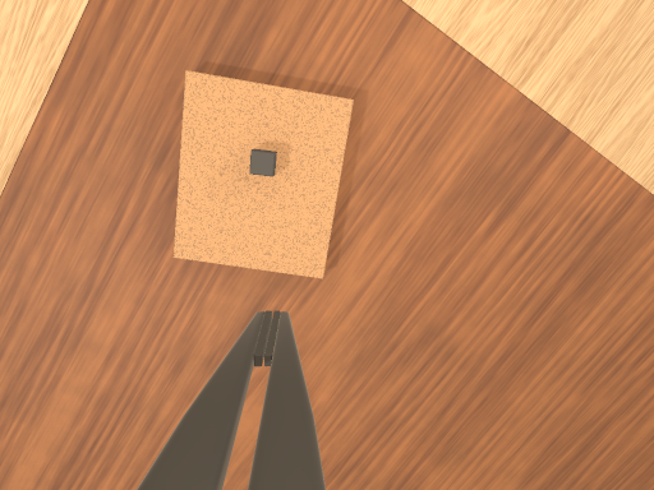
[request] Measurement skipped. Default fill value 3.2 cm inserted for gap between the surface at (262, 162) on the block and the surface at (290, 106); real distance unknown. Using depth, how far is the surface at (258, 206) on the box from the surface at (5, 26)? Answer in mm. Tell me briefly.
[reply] approx 1296 millimeters
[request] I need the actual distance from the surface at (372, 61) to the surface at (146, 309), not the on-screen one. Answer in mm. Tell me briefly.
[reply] The distance is about 328 millimeters.
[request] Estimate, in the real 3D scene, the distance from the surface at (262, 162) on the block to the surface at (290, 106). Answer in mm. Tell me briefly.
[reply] About 55 millimeters, straight-line.
